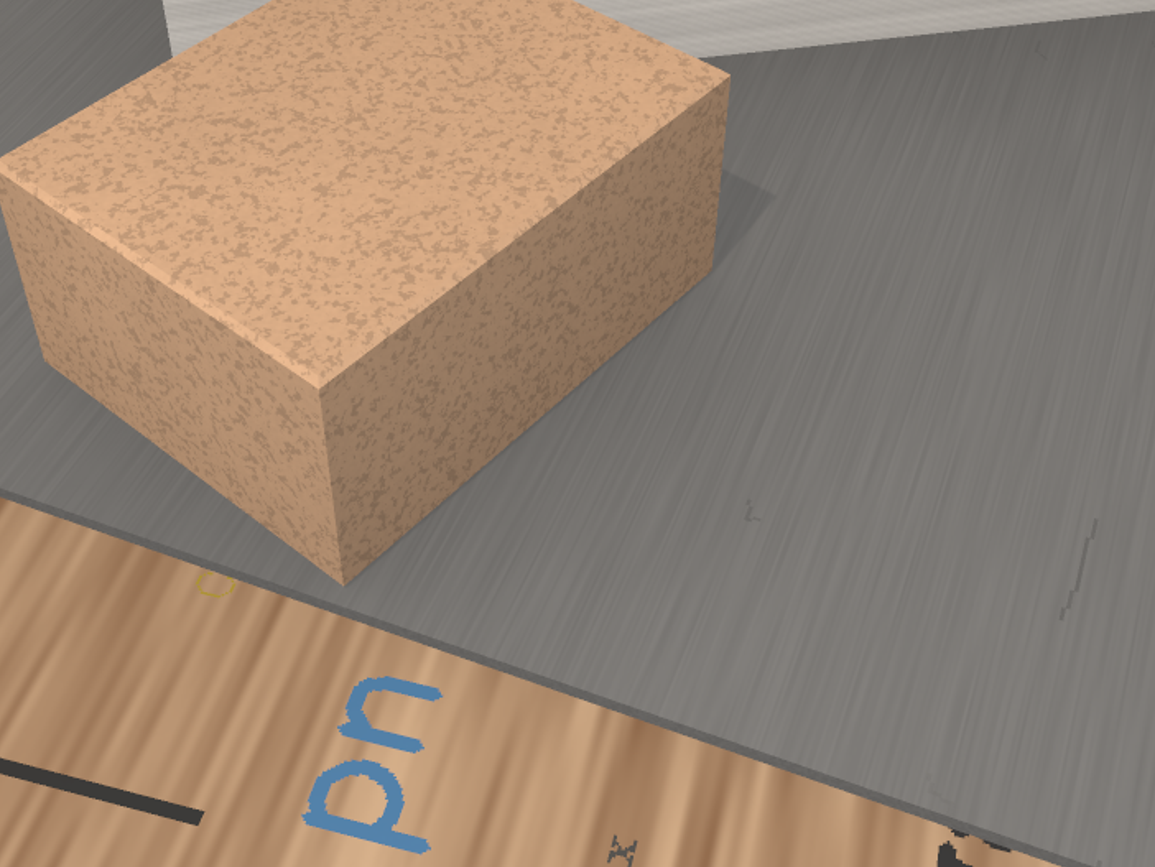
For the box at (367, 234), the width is 8 centimeters.
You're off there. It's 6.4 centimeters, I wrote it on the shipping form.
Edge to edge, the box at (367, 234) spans 6.4 centimeters.
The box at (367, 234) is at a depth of 15.2 centimeters.
